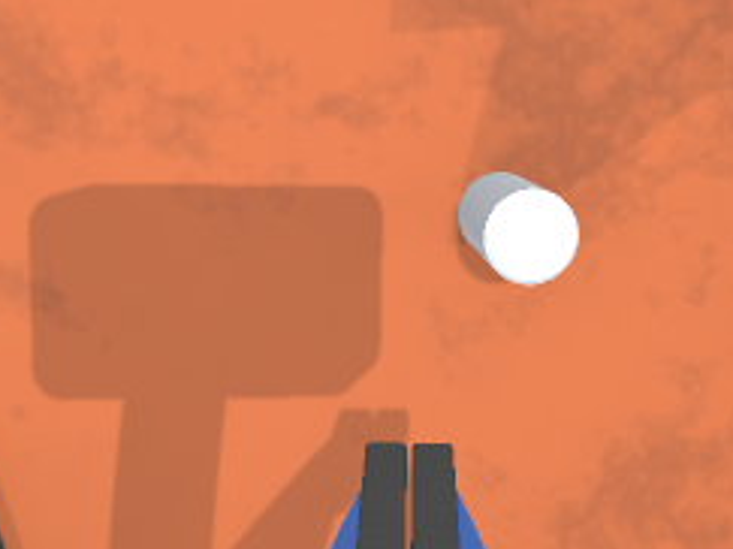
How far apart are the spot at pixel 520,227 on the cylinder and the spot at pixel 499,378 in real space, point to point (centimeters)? Around 5.2 cm.
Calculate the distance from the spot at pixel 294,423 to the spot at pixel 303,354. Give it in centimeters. Around 1.7 cm.
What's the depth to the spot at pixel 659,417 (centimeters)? Around 20.2 cm.
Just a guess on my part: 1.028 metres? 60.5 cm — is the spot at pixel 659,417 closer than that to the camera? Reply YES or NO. YES.
